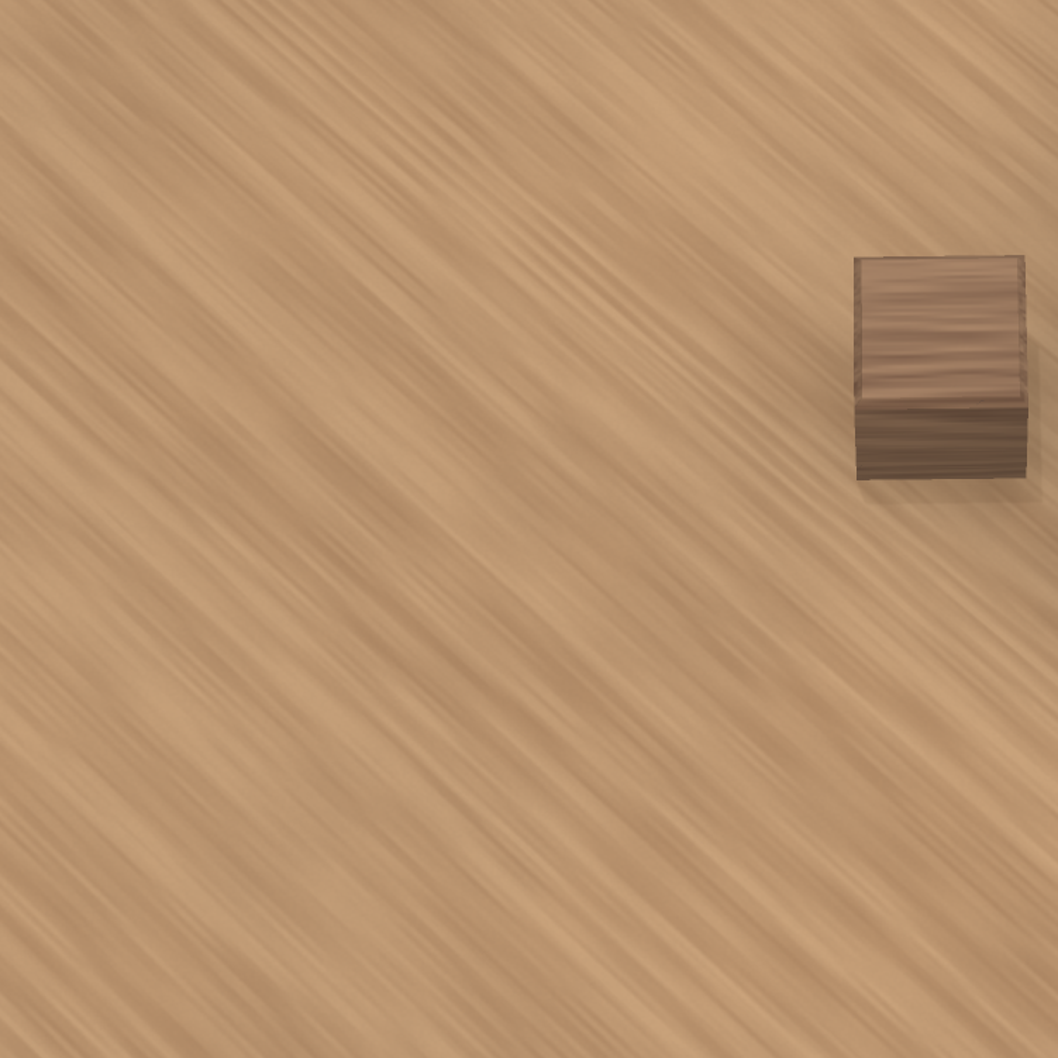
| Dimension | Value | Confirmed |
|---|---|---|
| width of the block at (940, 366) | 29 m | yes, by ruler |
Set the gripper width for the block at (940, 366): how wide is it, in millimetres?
I think there's been a mix-up: it looks like 29 millimeters, not 29 m.
